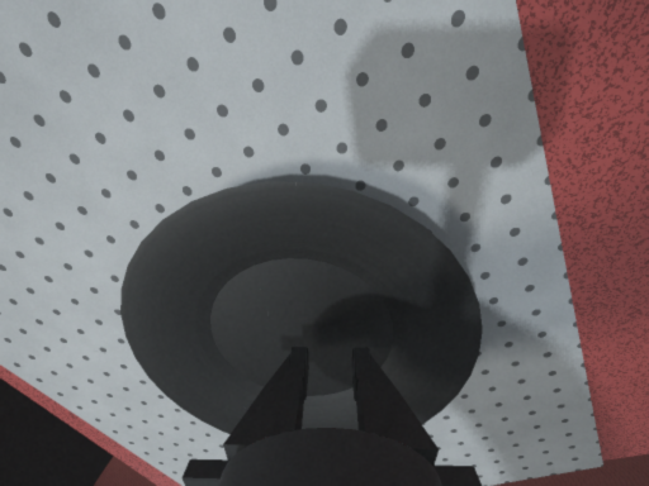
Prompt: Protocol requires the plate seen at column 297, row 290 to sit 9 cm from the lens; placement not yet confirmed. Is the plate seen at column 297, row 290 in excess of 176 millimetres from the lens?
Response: No.

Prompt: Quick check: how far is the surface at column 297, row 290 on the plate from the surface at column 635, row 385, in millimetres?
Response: Approx. 218 millimetres.

